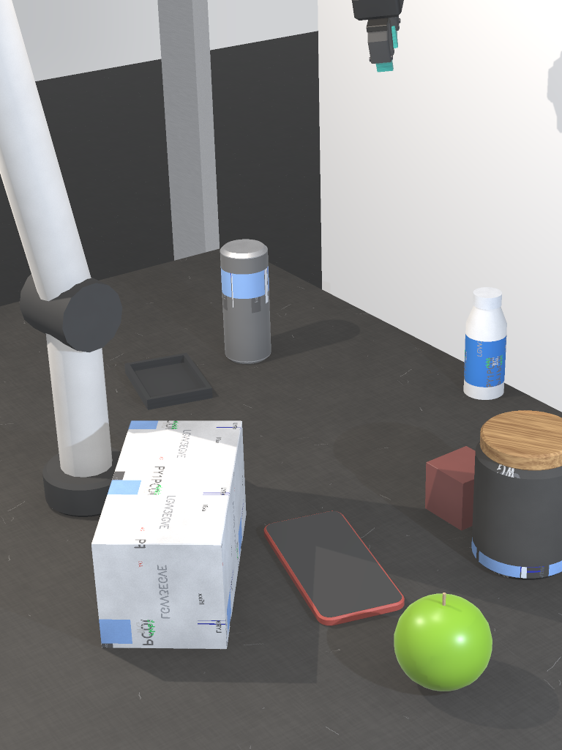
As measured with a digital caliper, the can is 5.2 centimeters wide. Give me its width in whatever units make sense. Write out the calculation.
Real size = 5.2 cm (from the question)
So the width is 5.2 cm.
